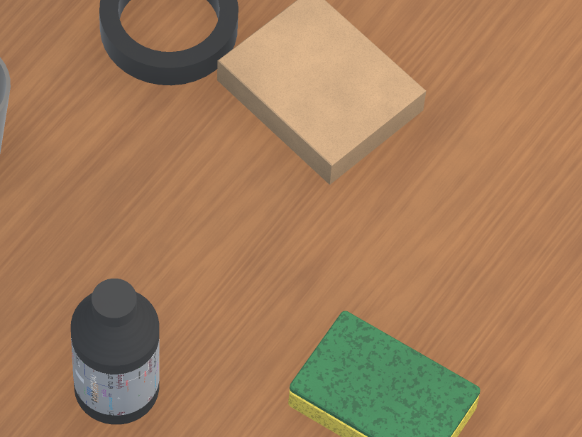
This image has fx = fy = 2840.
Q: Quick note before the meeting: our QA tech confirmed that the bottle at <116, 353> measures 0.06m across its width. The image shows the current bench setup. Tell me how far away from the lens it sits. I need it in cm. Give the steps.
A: Real size ≈ 6.0 cm, as given
Opposite edges: (72, 351), (159, 351)
Size in pixels = 159 − 72 = 87 px
Depth = focal length × real size / size in pixels = 2840 × 6.0 / 87 = 195.9 cm
